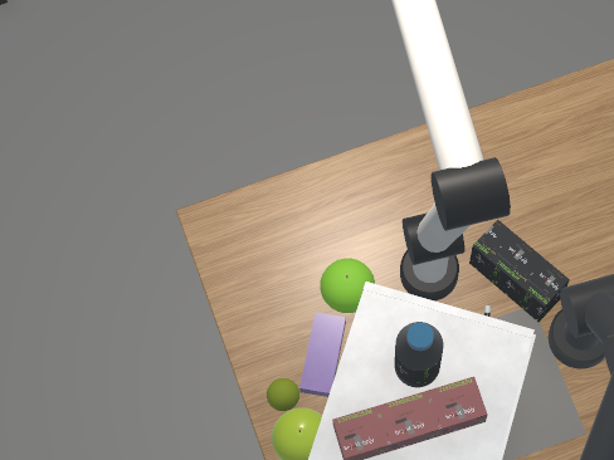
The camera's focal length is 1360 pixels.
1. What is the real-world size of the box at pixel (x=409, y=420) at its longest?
0.6 feet
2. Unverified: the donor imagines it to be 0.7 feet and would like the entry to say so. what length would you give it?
0.6 feet
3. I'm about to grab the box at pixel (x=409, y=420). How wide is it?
0.2 feet
